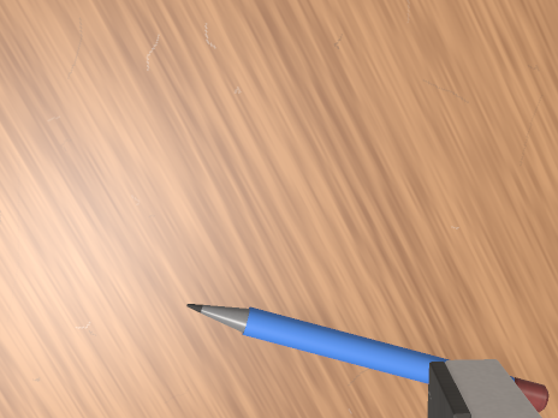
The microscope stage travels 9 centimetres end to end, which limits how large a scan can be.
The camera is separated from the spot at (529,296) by 26 centimetres.
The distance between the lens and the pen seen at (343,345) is 25 centimetres.
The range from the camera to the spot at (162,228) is 25 centimetres.
